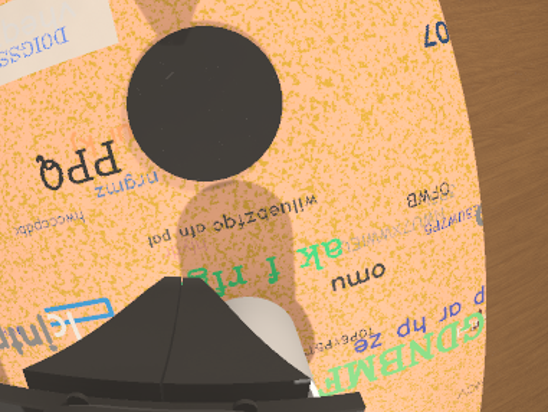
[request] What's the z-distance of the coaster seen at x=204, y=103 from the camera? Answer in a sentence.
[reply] The distance between the lens and the coaster seen at x=204, y=103 is 23 cm.
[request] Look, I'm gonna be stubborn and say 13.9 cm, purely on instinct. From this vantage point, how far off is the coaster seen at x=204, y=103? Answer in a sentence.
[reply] The distance between the lens and the coaster seen at x=204, y=103 is 23 cm.
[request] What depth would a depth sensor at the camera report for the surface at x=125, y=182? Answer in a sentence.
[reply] The distance from the camera to the surface at x=125, y=182 is 23.7 cm.
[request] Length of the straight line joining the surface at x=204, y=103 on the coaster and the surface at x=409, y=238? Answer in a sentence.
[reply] In the real scene, the surface at x=204, y=103 on the coaster and the surface at x=409, y=238 are separated by 16.4 cm, point to point.
